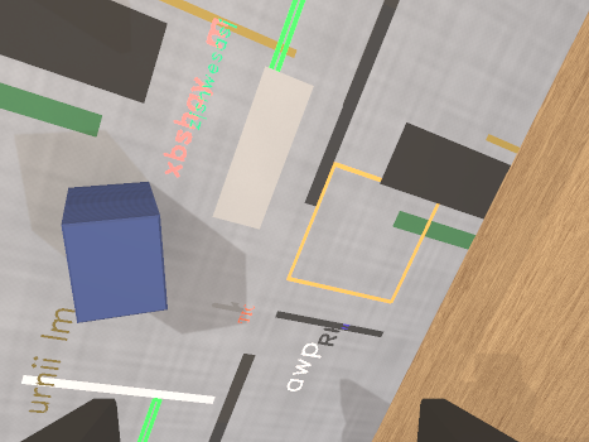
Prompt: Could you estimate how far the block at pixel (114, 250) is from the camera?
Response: Approx. 147 millimetres

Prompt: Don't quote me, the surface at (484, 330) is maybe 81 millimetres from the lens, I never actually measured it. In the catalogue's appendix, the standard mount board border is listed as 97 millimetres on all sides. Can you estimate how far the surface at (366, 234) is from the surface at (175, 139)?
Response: Approx. 95 millimetres

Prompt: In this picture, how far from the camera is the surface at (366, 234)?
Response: Approx. 226 millimetres

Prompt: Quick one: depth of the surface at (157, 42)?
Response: Approx. 169 millimetres

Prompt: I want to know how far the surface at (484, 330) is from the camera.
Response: Approx. 1197 millimetres

